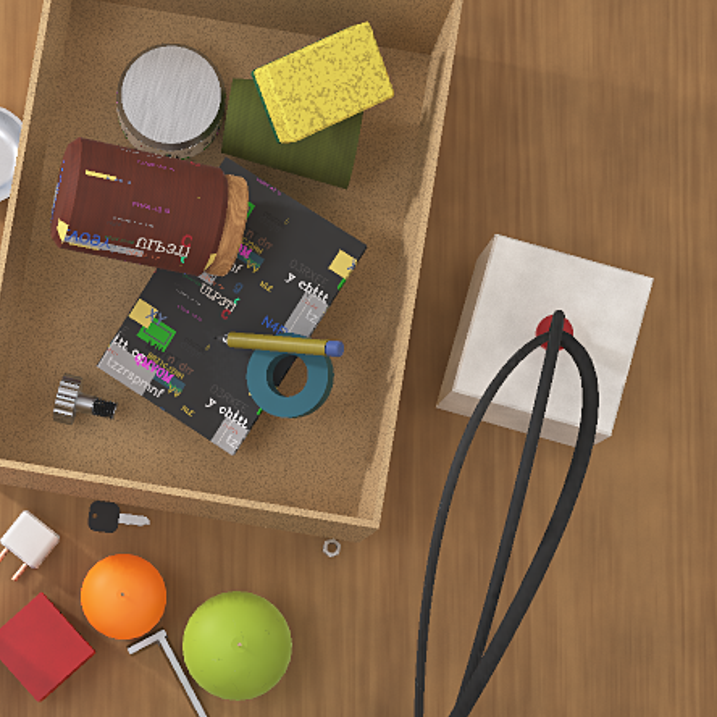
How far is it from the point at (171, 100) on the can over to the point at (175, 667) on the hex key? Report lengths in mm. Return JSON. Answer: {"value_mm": 439}
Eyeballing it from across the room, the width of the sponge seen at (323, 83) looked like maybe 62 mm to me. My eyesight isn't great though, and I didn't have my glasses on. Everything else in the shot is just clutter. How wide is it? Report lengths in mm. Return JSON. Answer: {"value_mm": 57}
